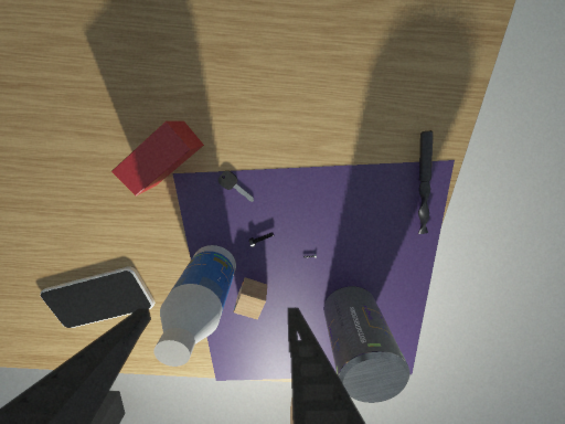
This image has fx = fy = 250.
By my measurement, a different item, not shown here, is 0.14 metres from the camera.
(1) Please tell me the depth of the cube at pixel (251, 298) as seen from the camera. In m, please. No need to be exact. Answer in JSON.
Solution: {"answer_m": 0.31}
